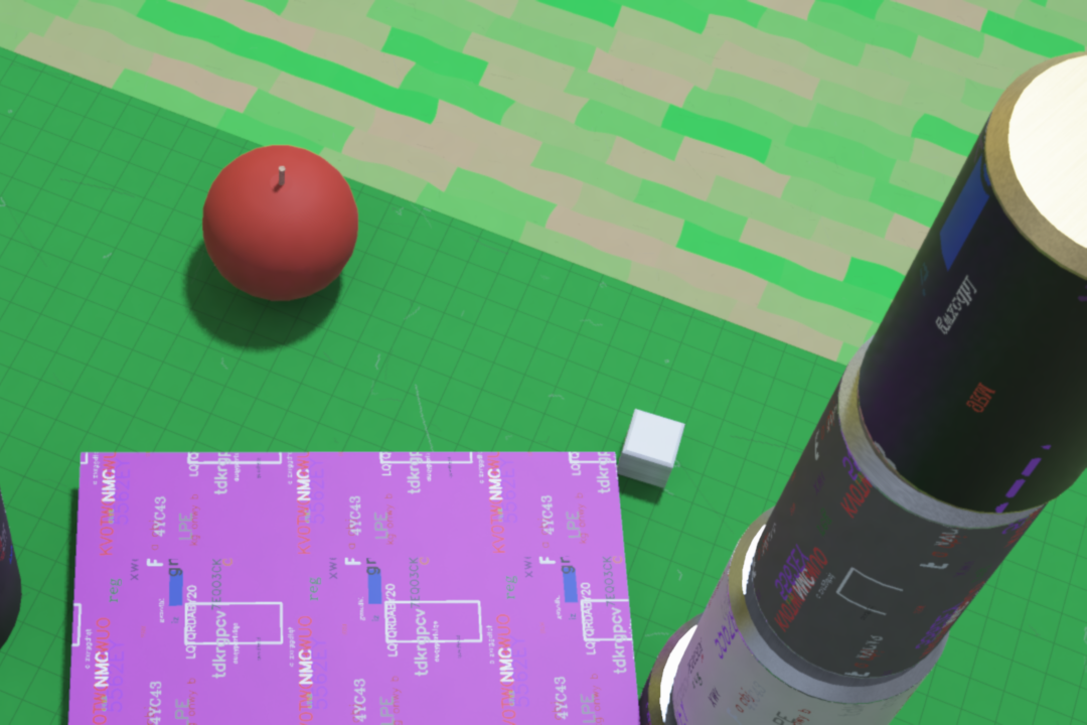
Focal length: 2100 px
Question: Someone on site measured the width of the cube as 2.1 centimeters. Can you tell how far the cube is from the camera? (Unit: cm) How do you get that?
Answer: Real span ≈ 2.1 cm (from the question)
Edges: (625, 441), (675, 456)
Apparent span = √((675 - 625)² + (456 - 441)²) = 52 px
Depth = focal length × real span / apparent span = 2100 × 2.1 / 52 = 84.8 cm
